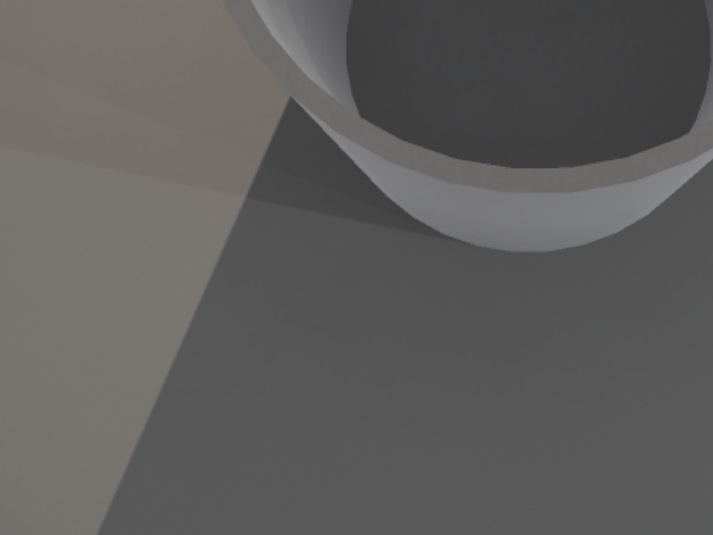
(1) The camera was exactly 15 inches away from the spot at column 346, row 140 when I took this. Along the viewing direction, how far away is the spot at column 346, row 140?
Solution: 15 inches.
